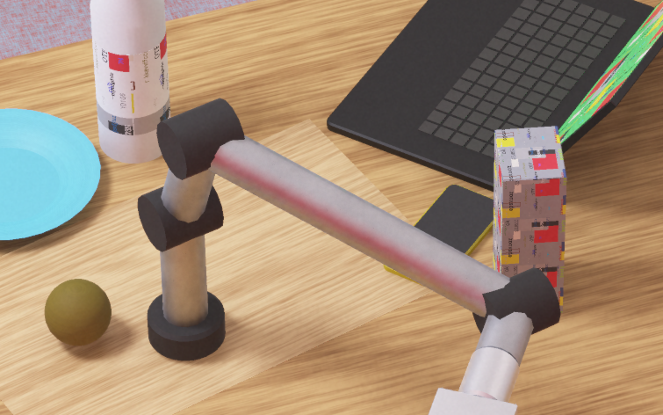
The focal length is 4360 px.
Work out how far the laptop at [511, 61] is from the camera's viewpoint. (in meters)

Roughly 4.64 metres.

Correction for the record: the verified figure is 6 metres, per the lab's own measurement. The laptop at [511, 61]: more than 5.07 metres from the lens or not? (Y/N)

Y.

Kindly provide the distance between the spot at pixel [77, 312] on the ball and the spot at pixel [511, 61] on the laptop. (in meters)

Roughly 0.79 metres.

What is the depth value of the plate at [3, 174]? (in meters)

Roughly 5.86 metres.

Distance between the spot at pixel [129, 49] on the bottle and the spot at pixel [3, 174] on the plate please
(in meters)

Roughly 0.27 metres.

